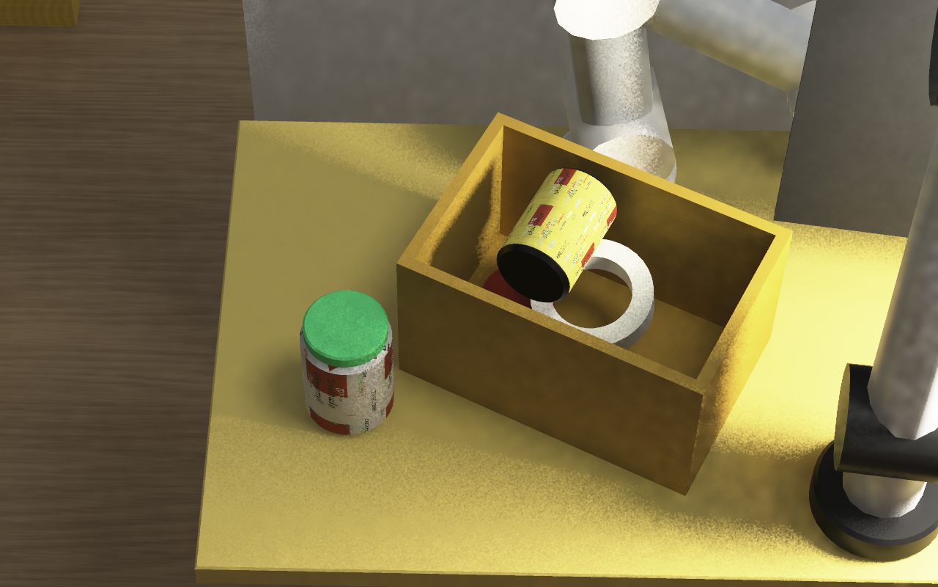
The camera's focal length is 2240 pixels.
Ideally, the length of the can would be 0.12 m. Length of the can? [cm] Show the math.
Distance from the camera ≈ 205.2 cm
Edges: (520, 293), (594, 176)
Apparent size = √((594 − 520)² + (293 − 176)²) = 138 px
Actual size = distance from the camera × apparent size / focal length = 205.2 × 138 / 2240 = 12.6 cm
